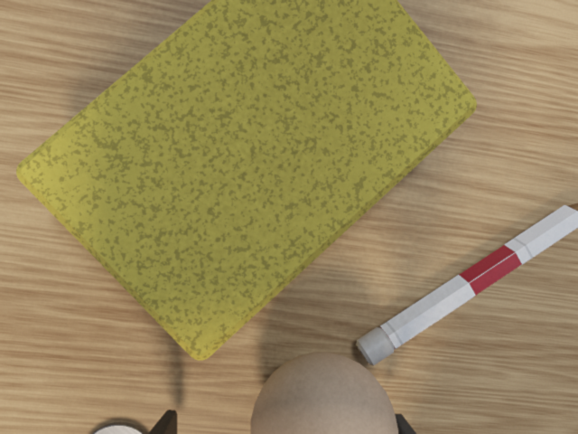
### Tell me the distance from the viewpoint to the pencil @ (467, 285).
around 0.129 meters

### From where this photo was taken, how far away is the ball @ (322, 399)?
around 0.099 meters

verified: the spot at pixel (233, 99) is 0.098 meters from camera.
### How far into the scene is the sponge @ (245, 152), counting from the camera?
around 0.099 meters

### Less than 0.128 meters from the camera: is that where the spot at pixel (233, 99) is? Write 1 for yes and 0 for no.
1

